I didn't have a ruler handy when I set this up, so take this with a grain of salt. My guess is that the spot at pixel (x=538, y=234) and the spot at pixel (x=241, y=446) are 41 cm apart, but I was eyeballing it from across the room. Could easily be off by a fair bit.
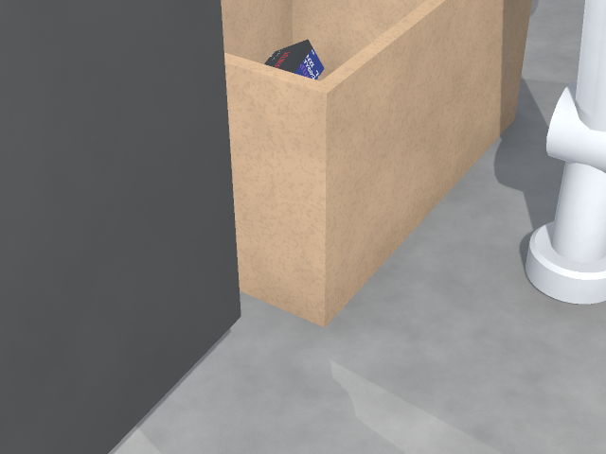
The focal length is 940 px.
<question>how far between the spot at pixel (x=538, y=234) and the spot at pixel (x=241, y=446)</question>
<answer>32.5 cm.</answer>
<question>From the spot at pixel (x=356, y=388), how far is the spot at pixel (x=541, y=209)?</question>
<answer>30 cm.</answer>
